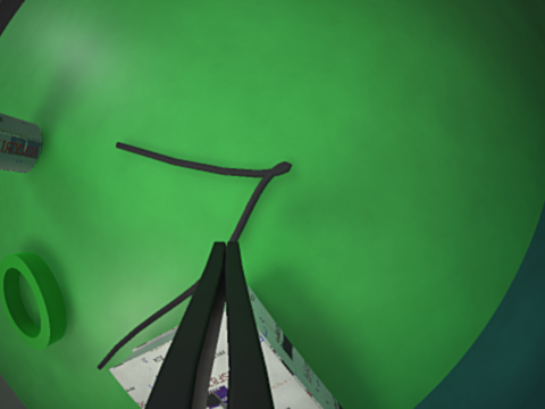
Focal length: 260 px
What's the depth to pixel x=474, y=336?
roughly 15.3 cm
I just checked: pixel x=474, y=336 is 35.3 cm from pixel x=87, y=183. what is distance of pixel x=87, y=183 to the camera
roughly 16.8 cm
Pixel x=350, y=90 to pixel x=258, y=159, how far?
roughly 8.1 cm
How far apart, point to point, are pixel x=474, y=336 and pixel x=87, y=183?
35.3 cm
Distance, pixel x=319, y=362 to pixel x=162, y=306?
roughly 12.2 cm
